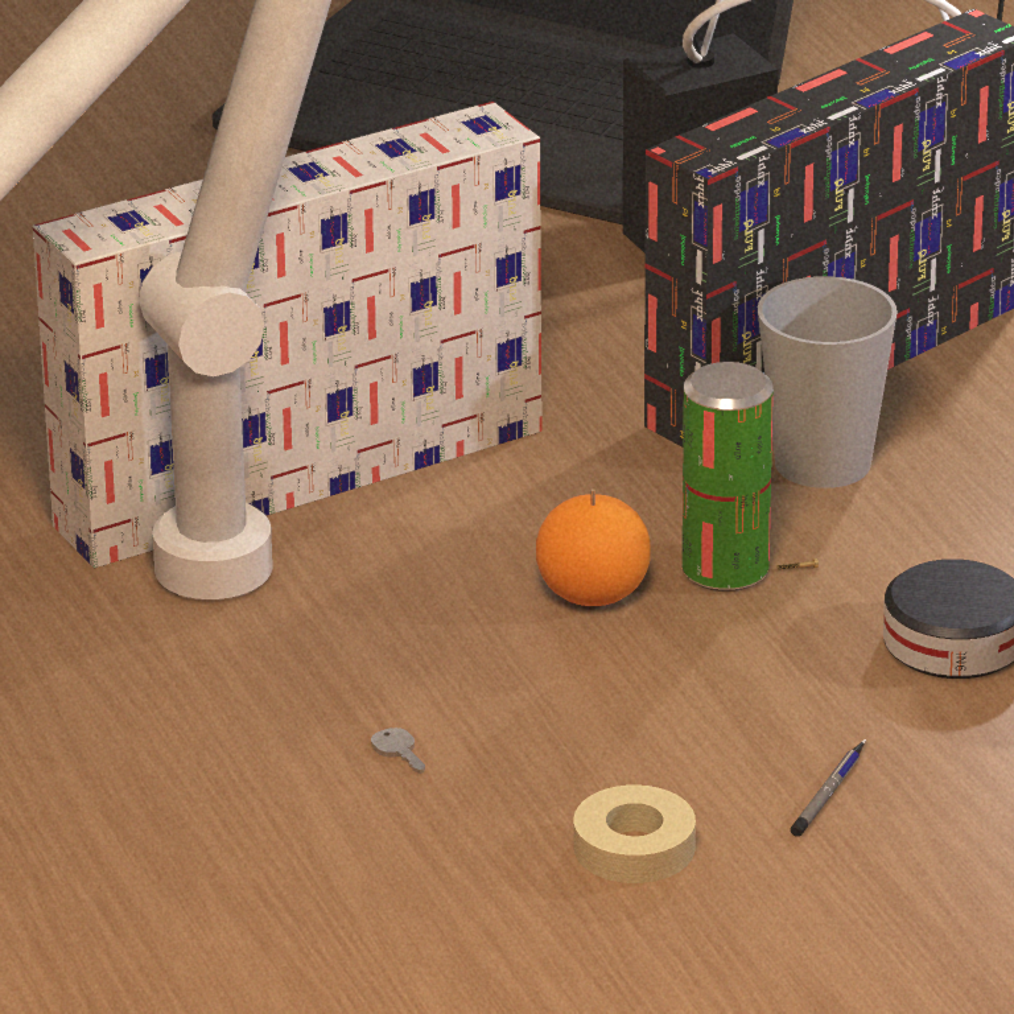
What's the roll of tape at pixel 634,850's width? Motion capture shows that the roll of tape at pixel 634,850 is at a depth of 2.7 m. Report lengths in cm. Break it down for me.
Distance ~ 270.0 cm (as stated)
Edges: (574, 833), (695, 833)
Size in the image = 695 - 574 = 121 px
Focal length ~ 4890 px
True size = distance * size in the image / focal length = 270.0 * 121 / 4890 = 6.7 cm
